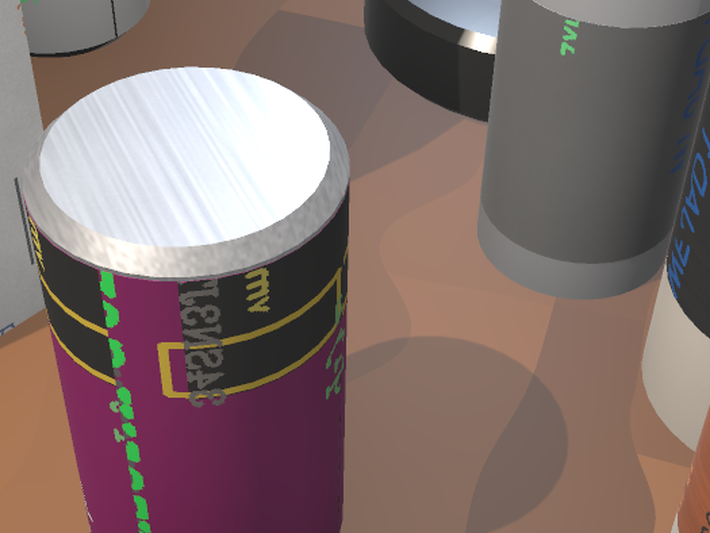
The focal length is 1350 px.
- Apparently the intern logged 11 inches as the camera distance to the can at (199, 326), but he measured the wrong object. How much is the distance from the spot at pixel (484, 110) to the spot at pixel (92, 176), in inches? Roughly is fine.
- 9 inches
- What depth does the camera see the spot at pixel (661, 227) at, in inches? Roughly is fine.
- 16 inches
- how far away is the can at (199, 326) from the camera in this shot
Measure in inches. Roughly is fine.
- 10 inches
